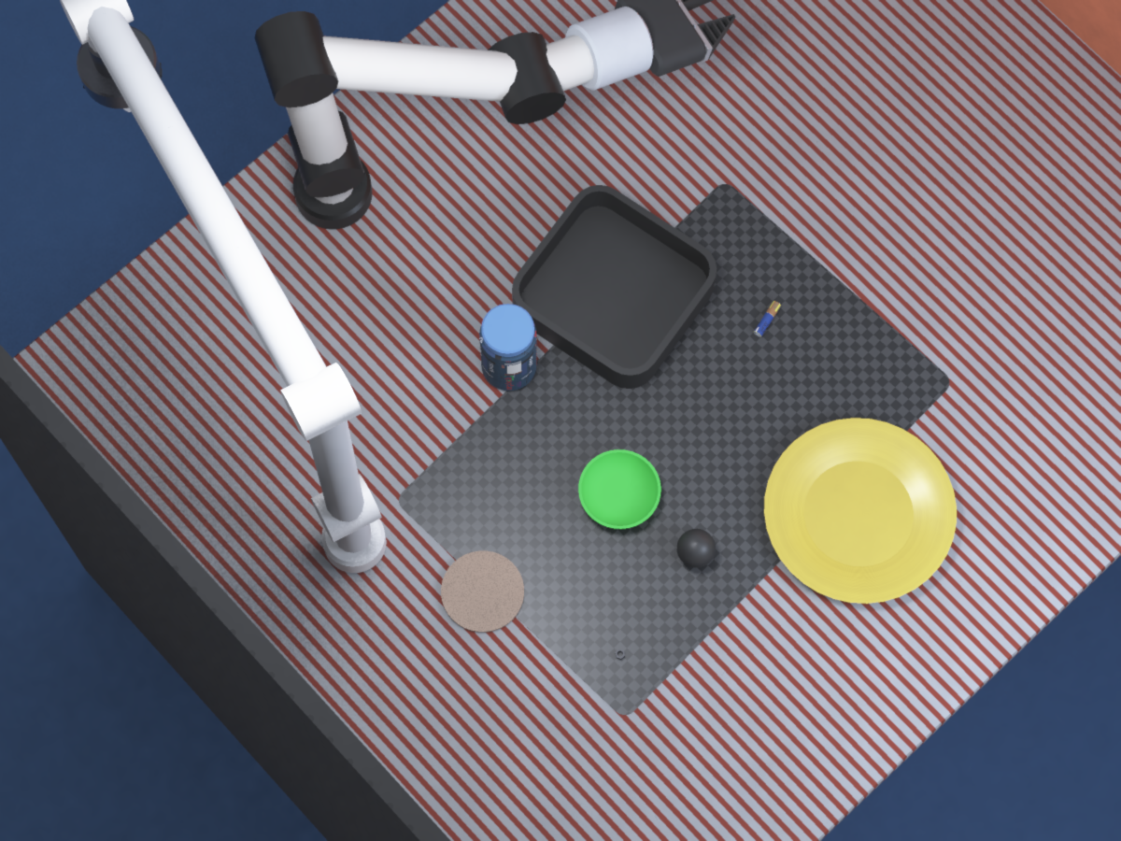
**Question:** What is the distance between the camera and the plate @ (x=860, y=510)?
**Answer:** 2.89 metres

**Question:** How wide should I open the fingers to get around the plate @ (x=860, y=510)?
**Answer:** 0.21 metres

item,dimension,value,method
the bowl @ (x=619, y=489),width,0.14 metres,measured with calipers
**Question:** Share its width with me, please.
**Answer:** 0.14 metres

